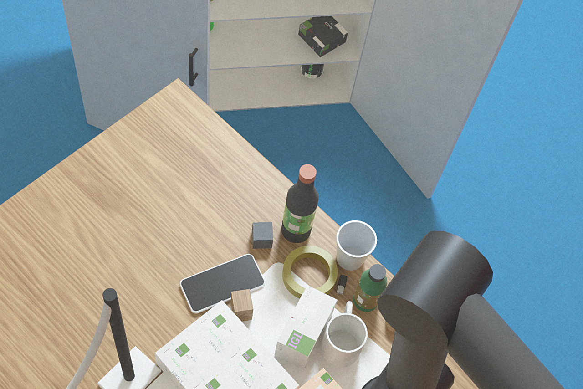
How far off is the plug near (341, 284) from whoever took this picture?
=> About 172 centimetres
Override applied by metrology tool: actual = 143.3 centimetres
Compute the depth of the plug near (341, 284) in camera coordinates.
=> 143.3 centimetres
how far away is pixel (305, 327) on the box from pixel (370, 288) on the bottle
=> About 11.5 centimetres
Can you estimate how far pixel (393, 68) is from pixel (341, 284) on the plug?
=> About 80.8 centimetres
